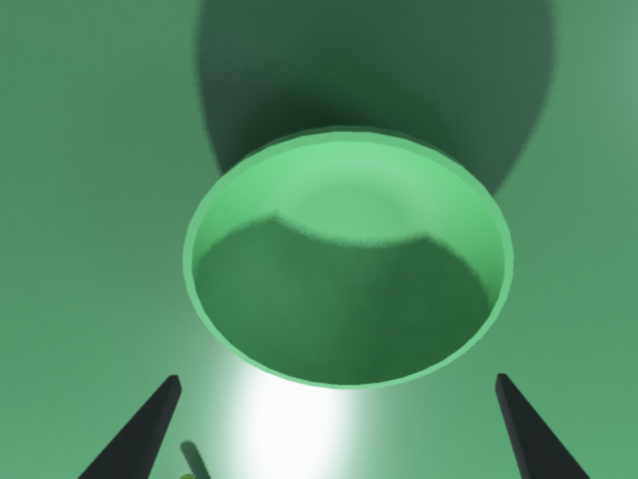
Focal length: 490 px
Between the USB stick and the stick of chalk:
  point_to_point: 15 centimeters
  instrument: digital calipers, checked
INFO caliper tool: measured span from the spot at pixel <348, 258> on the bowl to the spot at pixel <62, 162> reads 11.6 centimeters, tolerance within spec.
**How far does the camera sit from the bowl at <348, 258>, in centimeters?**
roughly 20.6 centimeters

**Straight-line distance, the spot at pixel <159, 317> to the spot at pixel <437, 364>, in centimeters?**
roughly 13.1 centimeters

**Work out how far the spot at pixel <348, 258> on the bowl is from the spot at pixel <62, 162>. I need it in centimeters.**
11.6 centimeters

